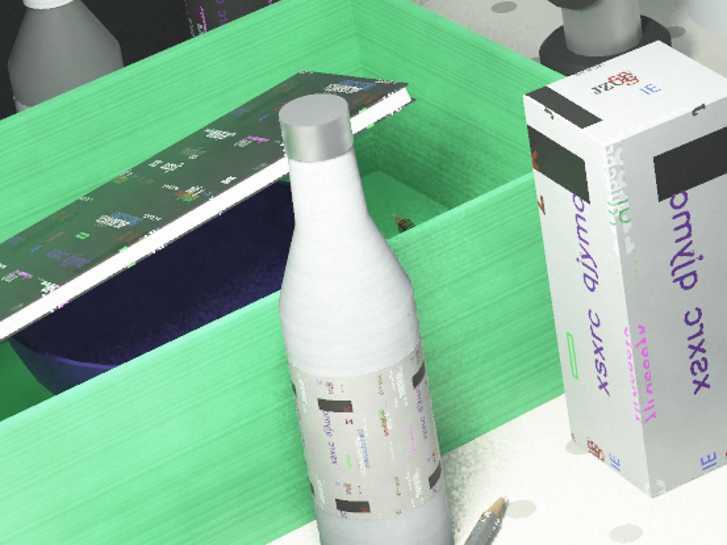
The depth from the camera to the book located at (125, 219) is 1.8 m.
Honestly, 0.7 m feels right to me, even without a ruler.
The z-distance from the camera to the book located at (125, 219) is 1.8 m.
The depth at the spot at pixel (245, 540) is 1.7 m.
